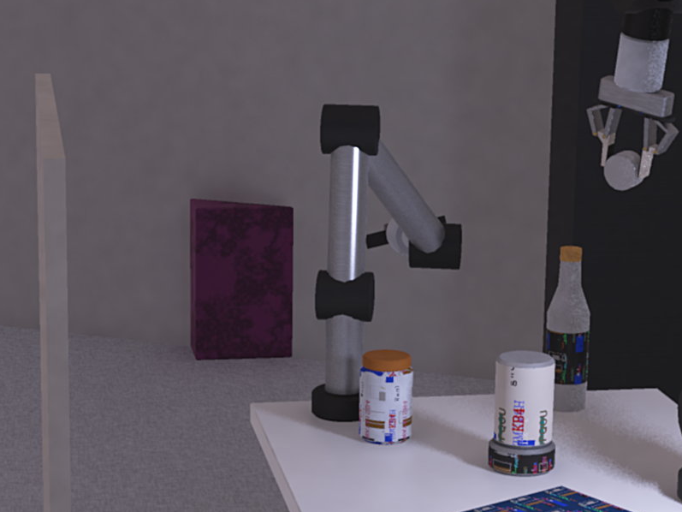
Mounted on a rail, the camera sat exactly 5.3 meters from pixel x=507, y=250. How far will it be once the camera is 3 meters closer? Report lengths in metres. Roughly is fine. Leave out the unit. 2.3
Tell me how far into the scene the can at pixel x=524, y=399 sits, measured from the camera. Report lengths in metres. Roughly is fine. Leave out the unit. 2.4
